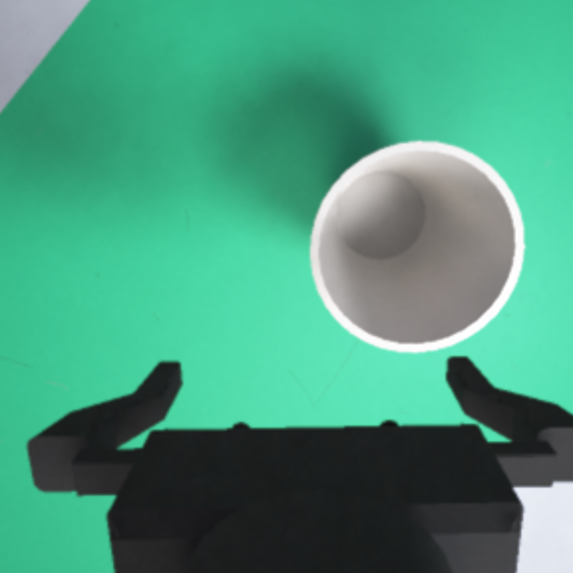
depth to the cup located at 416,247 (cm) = 28.7
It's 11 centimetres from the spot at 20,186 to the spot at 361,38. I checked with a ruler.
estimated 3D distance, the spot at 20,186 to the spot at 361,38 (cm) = 11
